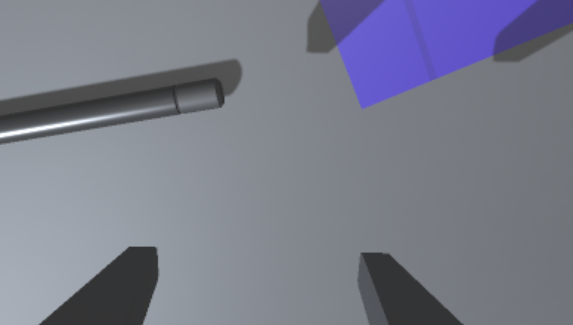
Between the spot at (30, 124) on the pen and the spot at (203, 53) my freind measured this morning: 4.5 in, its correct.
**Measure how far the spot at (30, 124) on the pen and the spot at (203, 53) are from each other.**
4.5 in

